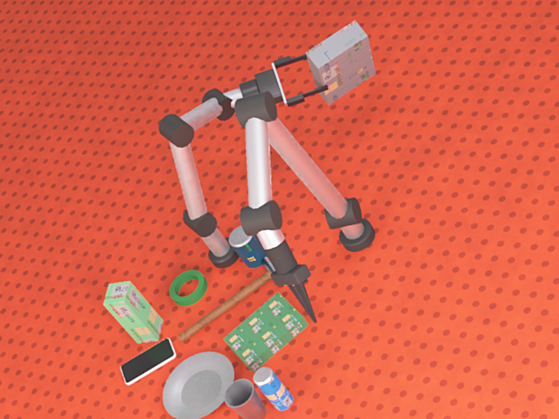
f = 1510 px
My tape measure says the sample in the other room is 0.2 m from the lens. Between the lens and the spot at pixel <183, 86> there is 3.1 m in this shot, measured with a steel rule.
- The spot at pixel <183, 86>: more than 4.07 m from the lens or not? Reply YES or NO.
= NO.
